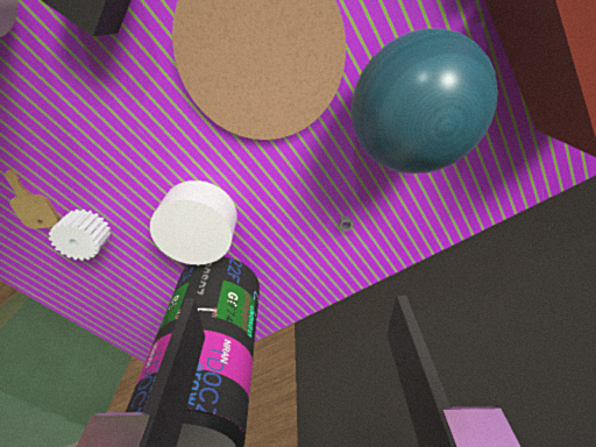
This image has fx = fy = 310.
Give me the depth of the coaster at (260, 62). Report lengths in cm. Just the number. 17
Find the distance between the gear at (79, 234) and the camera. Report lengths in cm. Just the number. 21.1
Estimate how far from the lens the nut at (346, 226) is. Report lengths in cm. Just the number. 23.4
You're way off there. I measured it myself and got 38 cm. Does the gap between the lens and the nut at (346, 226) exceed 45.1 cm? no
